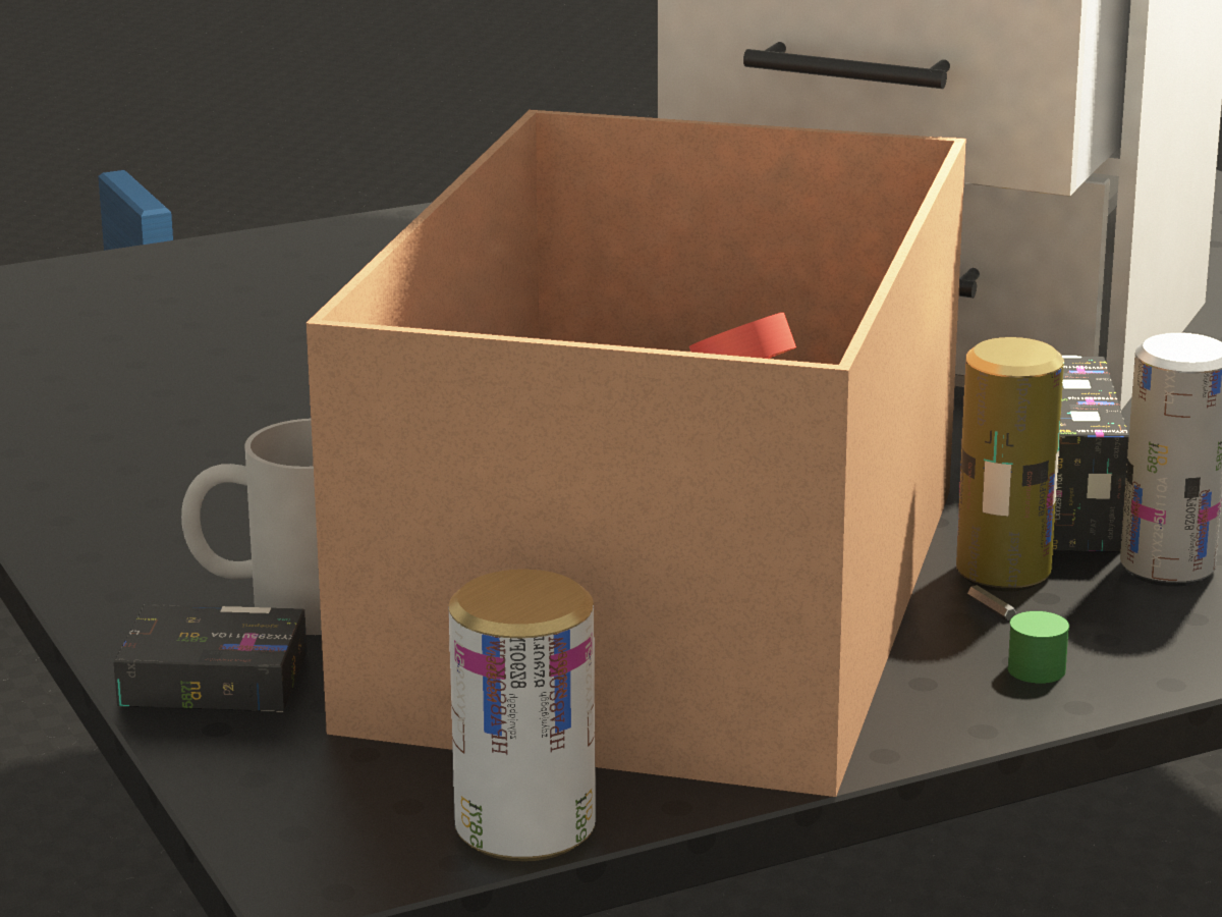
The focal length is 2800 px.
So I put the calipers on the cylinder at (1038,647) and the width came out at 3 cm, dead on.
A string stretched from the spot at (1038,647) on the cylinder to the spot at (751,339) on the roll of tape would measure 22 cm.
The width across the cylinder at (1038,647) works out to 3 cm.
